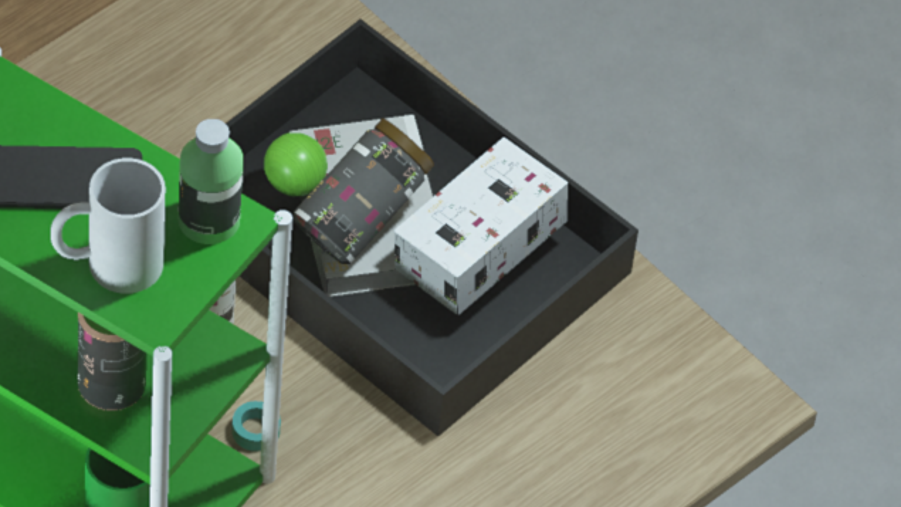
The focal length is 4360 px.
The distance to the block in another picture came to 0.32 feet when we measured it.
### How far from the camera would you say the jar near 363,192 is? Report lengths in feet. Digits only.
14.7

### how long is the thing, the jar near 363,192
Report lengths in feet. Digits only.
0.5

